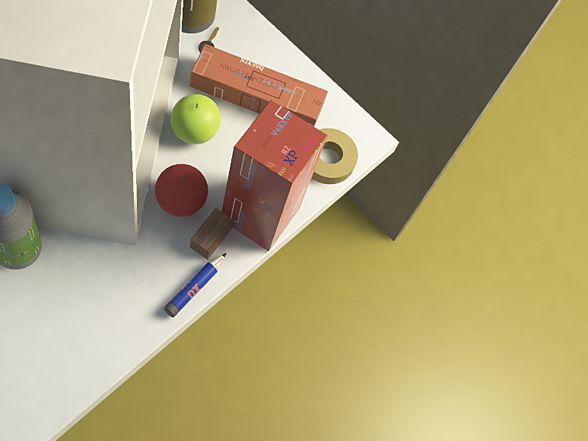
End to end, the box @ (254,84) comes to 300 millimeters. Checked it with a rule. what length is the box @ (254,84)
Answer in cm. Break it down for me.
True span ≈ 30.0 cm (from the question)
There's nothing to calculate: the length is 30.0 cm.
